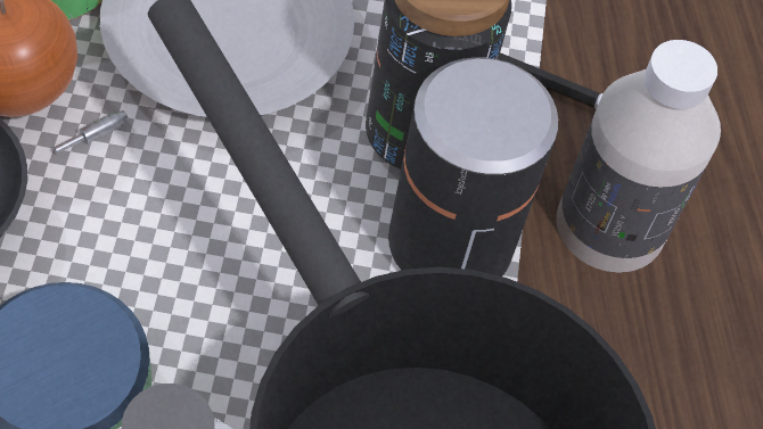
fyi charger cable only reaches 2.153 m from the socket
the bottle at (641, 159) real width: 0.056 m
